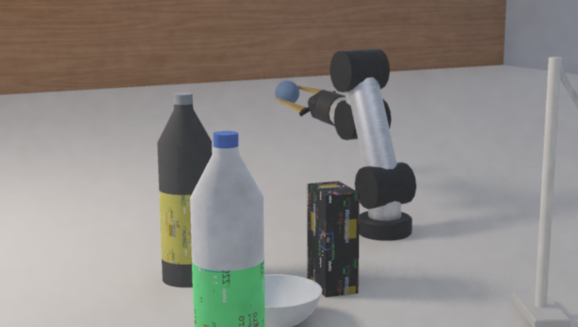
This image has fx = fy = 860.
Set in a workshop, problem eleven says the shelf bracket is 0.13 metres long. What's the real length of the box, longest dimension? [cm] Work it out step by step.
Distance from the camera ≈ 137.4 cm
Edges: (333, 181), (333, 296)
Apparent size = 296 - 181 = 115 px
True size = distance from the camera * apparent size / focal length = 137.4 * 115 / 860 = 18.4 cm
